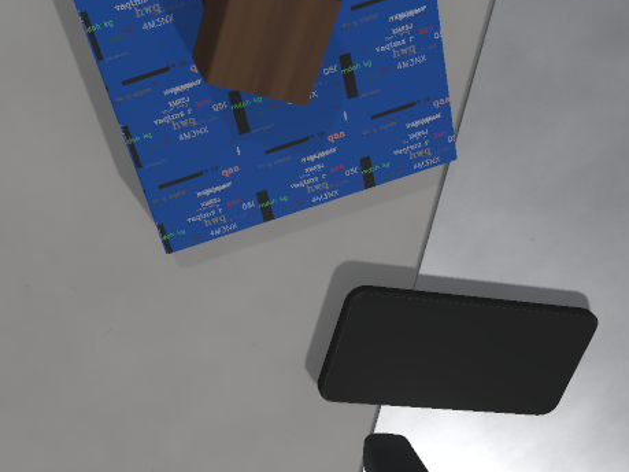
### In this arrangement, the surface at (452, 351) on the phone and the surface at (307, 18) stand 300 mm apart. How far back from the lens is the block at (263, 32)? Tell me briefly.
That's 337 mm.

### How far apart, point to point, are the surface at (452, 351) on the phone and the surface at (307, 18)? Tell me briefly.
It's 300 mm, as stated.

